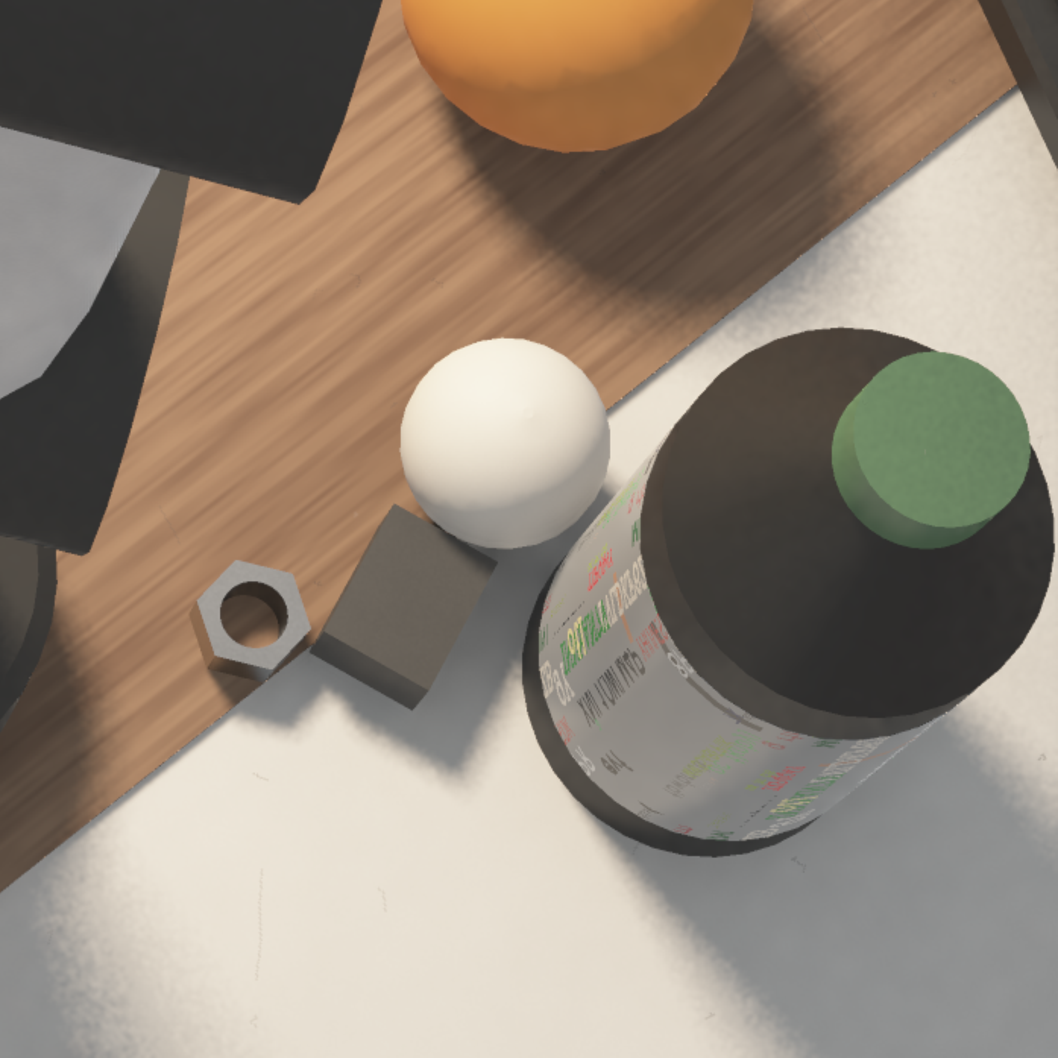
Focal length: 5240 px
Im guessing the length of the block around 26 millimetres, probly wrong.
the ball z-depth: 970 millimetres
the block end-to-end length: 32 millimetres
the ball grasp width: 39 millimetres
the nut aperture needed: 24 millimetres
